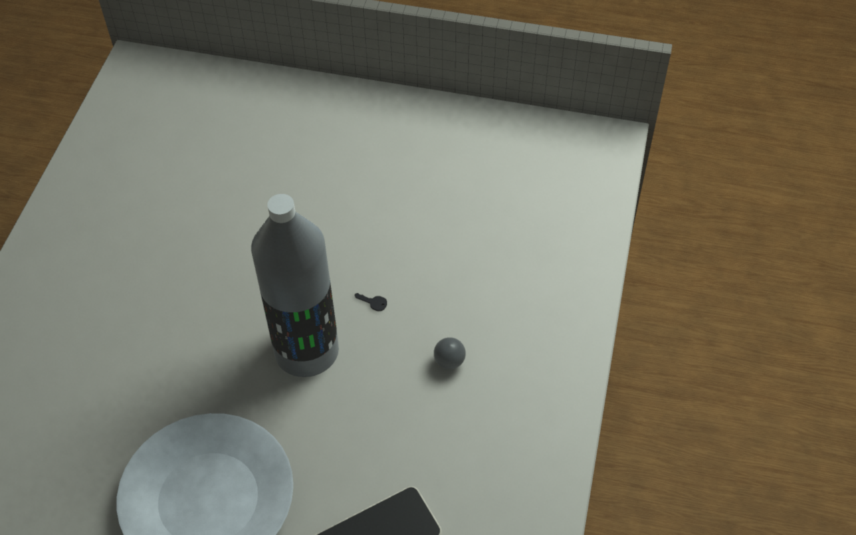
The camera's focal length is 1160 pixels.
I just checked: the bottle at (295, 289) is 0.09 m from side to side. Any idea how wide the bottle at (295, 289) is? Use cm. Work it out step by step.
Real size ≈ 9.0 cm, as given
There's nothing to calculate: the width is 9.0 cm.
